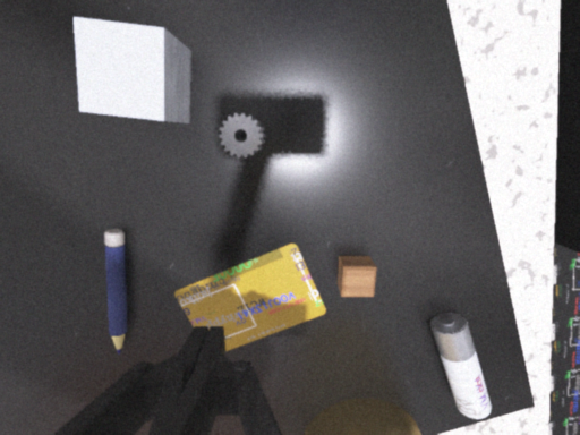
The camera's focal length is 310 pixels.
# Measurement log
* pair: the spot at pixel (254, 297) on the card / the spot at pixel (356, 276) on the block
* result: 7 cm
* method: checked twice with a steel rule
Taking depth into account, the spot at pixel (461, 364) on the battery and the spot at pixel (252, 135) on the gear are 19 cm apart.
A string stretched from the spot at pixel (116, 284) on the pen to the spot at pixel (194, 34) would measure 15 cm.
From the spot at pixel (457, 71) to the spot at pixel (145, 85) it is 16 cm.
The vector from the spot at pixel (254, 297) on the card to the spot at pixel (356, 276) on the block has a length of 7 cm.
